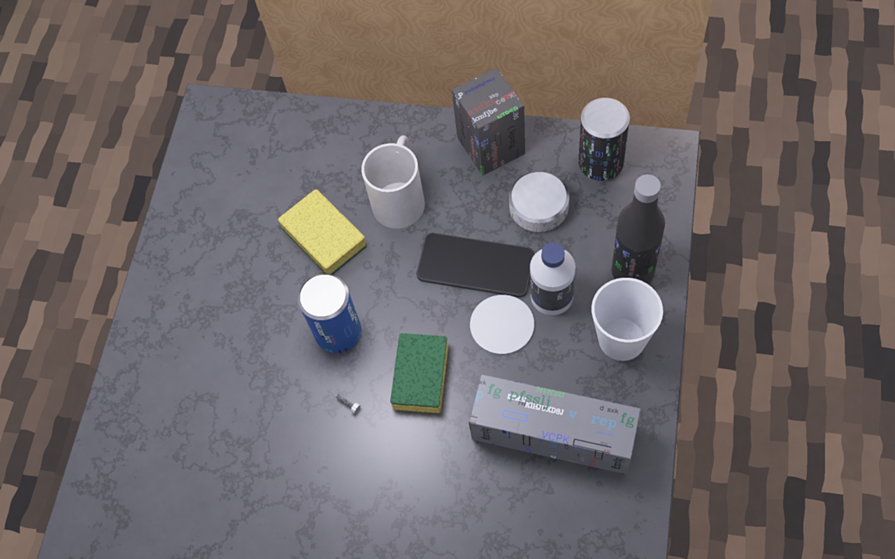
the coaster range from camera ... 150 cm.
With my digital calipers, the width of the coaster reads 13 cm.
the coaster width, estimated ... 13 cm.
